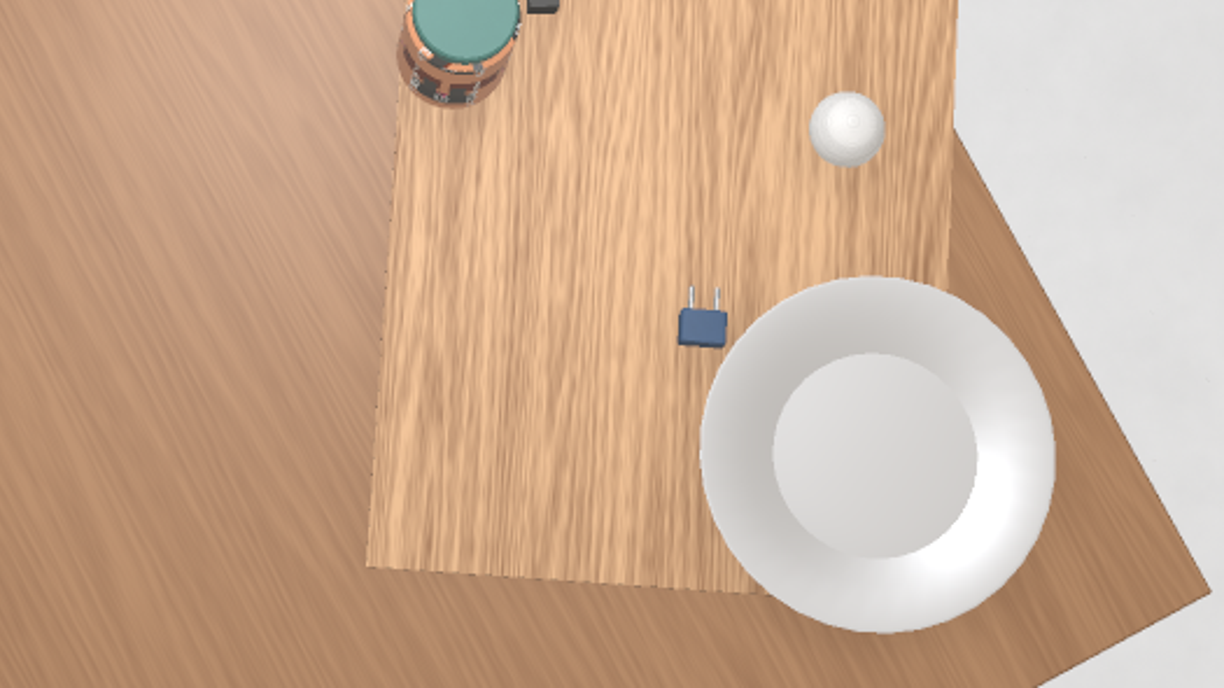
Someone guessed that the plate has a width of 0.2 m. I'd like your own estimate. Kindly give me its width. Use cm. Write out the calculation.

Depth ~ 327.6 cm
Endpoints: (750, 327), (1004, 581)
Size in pixels = sqrt((1004 - 750)**2 + (581 - 327)**2) = 359 px
Focal length ~ 4440 px
Real size = depth * size in pixels / focal length = 327.6 * 359 / 4440 = 26.5 cm
